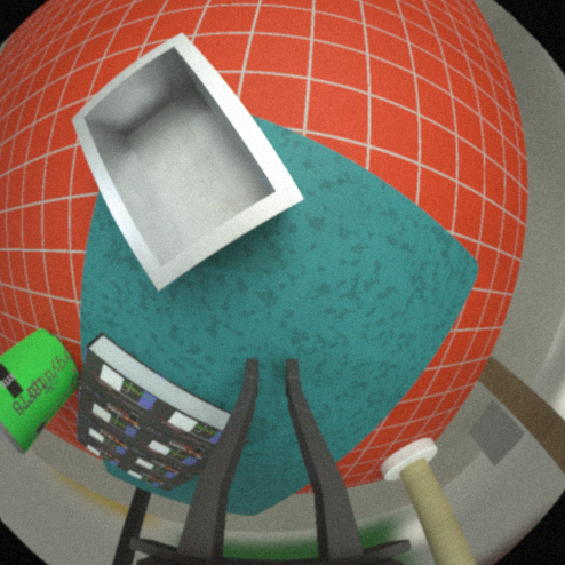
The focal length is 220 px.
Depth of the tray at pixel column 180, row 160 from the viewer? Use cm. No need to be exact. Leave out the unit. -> 10
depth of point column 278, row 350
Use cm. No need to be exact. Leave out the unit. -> 15
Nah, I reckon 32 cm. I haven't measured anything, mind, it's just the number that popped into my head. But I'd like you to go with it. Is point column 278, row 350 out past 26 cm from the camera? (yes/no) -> No.
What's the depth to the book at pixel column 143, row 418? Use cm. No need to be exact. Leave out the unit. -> 13
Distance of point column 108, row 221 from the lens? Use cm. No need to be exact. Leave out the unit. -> 11
